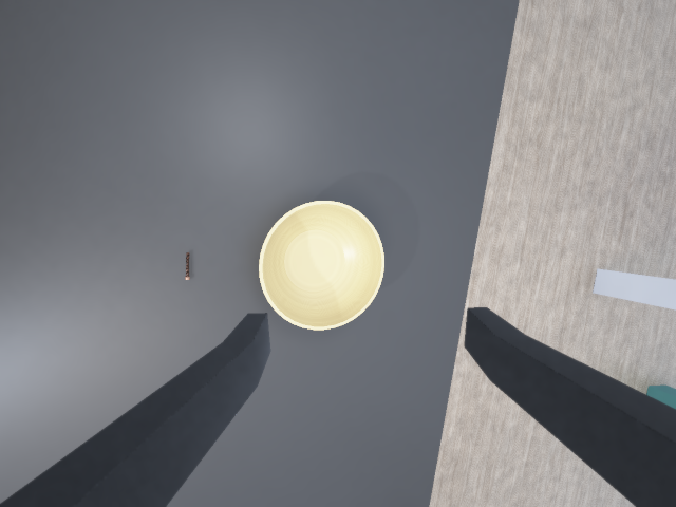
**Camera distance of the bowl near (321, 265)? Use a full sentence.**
Relative to the camera, the bowl near (321, 265) sits at a depth of 316 mm.

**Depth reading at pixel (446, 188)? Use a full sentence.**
Pixel (446, 188) sits 361 mm from the camera.

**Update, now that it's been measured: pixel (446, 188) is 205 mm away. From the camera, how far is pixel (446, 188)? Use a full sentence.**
The depth of pixel (446, 188) is 205 mm.

